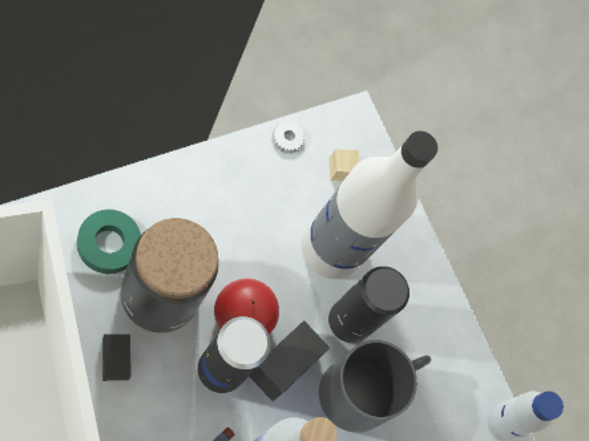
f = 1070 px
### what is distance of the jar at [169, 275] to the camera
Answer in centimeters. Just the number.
103.9

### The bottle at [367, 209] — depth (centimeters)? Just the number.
105.7

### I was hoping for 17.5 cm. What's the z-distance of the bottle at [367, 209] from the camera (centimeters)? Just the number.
105.7

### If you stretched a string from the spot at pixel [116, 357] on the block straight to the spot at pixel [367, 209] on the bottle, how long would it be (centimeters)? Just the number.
31

